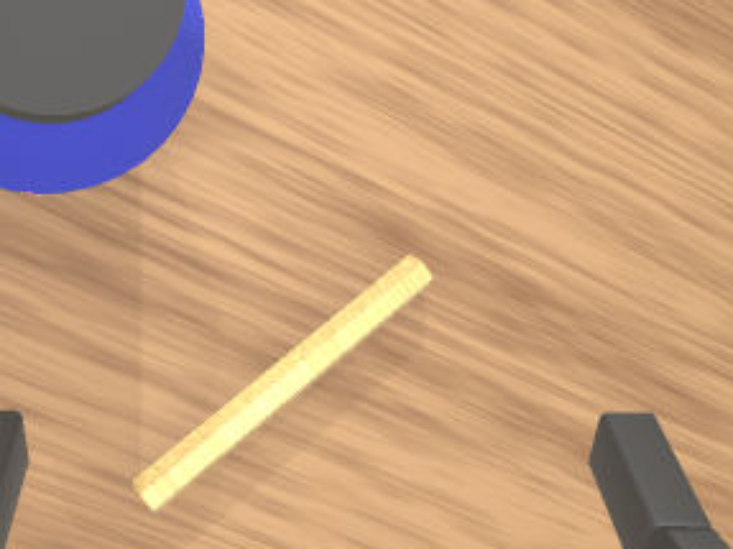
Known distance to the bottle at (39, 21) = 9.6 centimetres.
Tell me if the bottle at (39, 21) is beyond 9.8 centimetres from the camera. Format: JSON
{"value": false}

